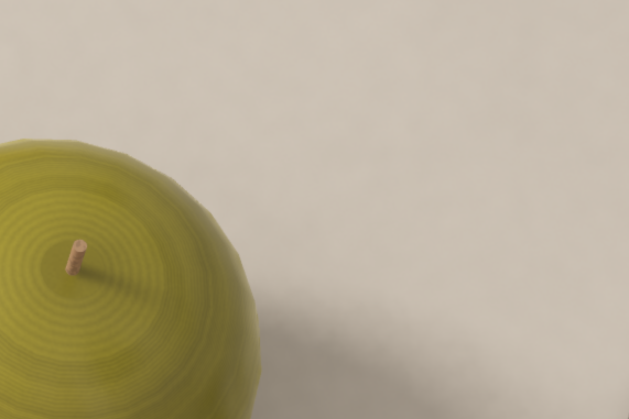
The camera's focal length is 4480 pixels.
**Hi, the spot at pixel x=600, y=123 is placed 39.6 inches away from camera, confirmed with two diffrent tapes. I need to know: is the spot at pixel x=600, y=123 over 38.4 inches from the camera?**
Yes

